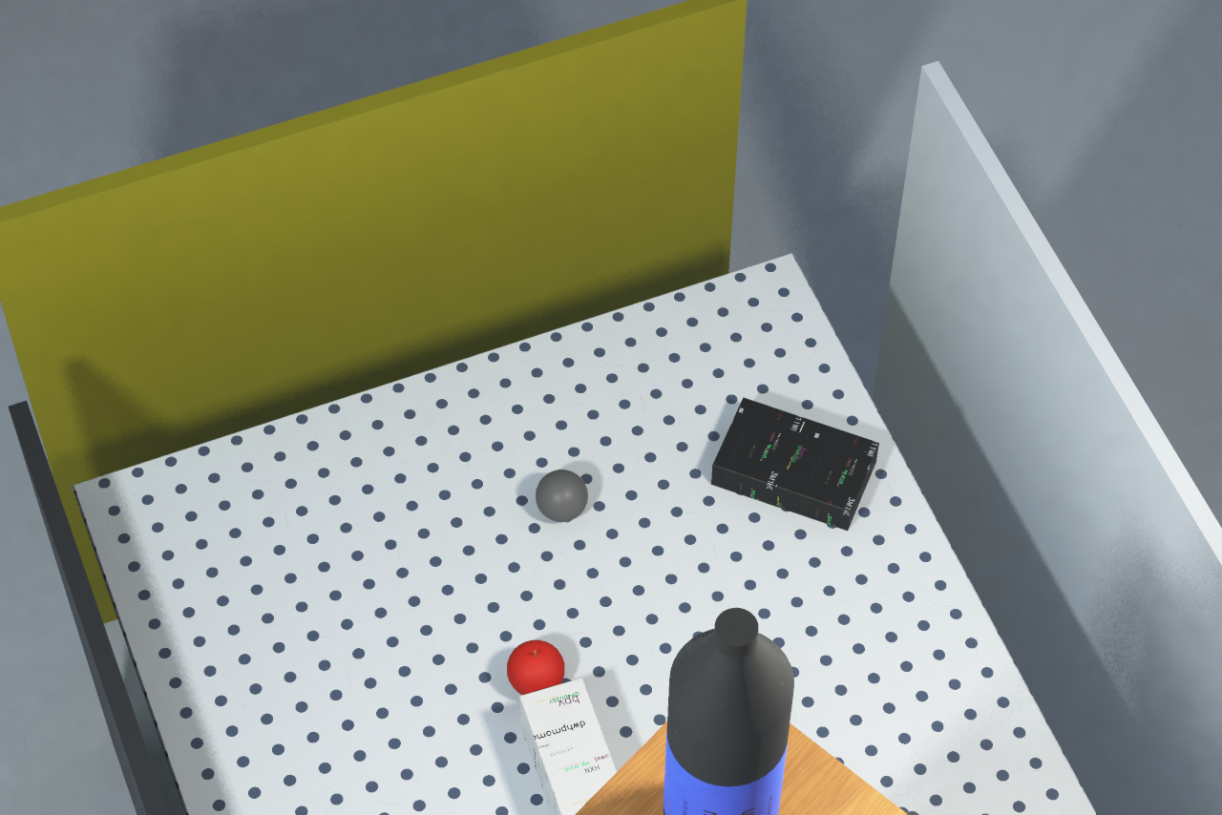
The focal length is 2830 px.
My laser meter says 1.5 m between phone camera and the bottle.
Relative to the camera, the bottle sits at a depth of 1.5 m.
